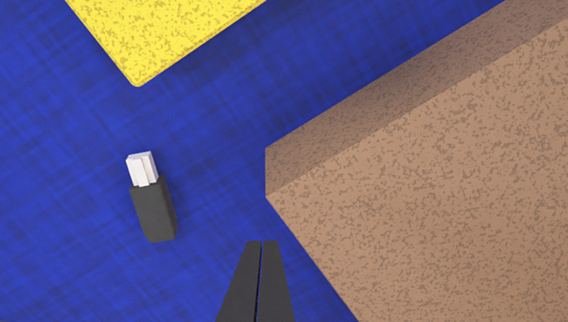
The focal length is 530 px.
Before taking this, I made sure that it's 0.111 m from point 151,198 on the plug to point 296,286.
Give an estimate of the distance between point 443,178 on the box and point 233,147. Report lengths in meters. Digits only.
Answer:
0.118
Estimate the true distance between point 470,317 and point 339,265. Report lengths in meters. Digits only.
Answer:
0.078
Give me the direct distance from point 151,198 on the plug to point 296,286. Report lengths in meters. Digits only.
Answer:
0.111
